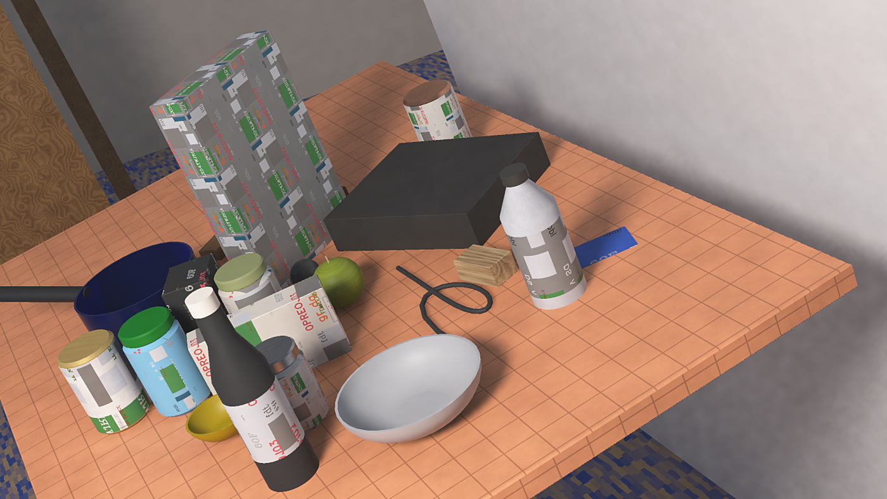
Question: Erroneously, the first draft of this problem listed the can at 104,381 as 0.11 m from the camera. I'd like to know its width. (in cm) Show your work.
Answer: Distance ≈ 164.3 cm
Edges: (78, 398), (131, 366)
Size in the image = √((131 − 78)² + (398 − 366)²) = 62 px
Focal length ≈ 1370 px
Physical size = distance × size in the image / focal length = 164.3 × 62 / 1370 = 7.4 cm
